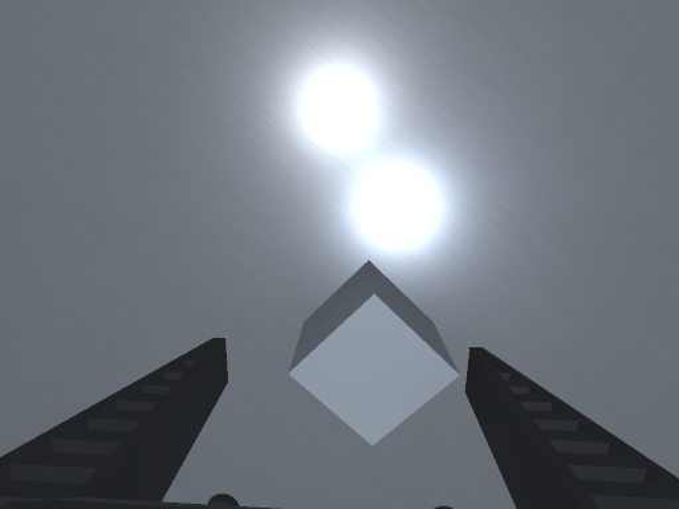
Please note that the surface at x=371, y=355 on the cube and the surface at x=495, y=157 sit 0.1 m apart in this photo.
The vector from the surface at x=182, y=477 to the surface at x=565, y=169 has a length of 0.25 m.
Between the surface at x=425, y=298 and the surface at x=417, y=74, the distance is 0.1 m.
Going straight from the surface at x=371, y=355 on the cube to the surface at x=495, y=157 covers 0.1 m.
